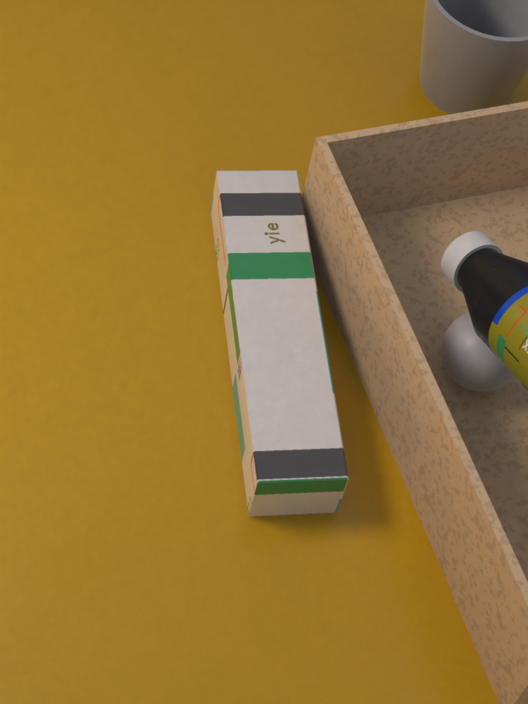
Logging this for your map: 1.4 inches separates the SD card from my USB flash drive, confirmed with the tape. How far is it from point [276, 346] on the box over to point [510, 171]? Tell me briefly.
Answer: 7.9 inches
